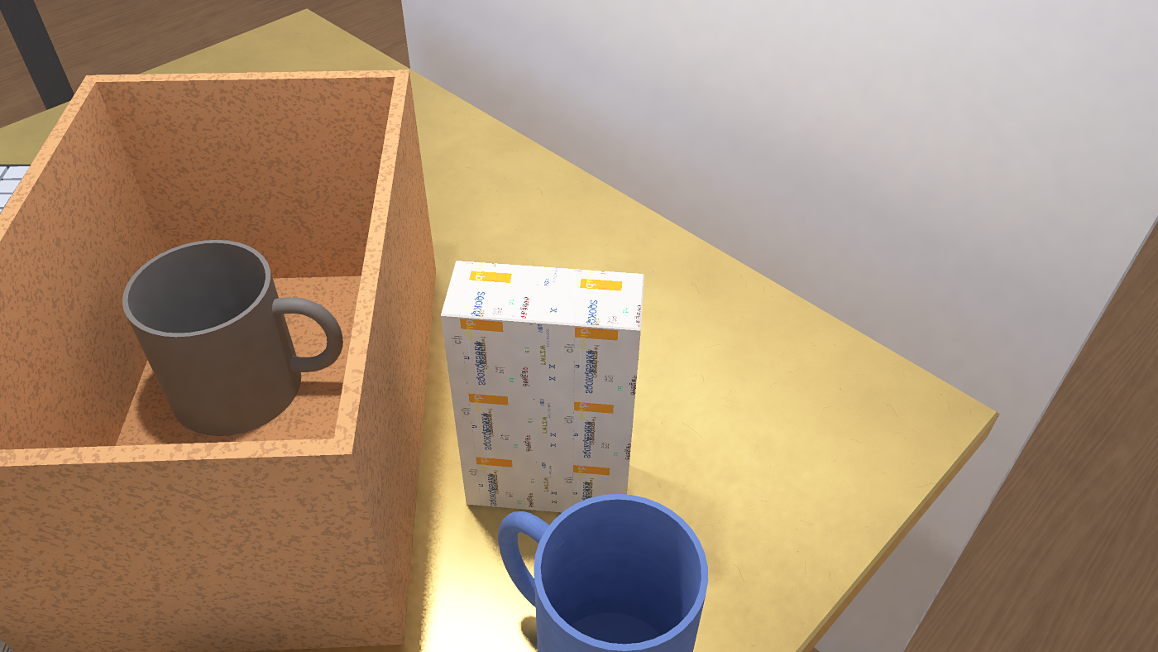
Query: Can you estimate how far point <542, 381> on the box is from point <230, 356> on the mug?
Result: 20 cm
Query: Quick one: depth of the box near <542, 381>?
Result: 47 cm
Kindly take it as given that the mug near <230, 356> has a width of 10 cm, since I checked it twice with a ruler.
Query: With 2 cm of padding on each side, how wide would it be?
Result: 14 cm
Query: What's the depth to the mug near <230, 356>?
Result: 58 cm
